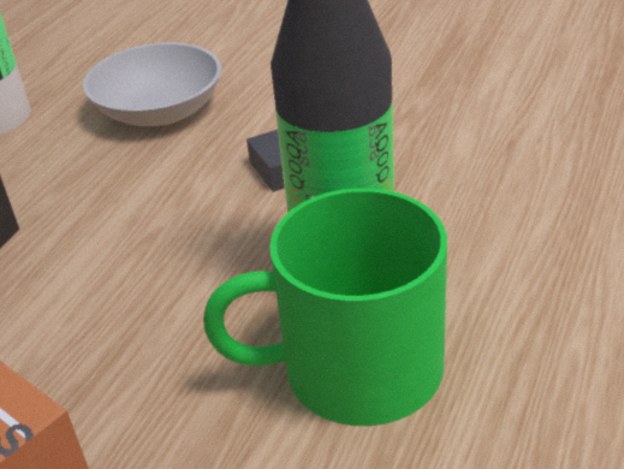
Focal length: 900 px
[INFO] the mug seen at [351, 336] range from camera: 40.4 centimeters.
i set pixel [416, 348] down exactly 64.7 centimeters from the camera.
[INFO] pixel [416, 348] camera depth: 64.7 centimeters.
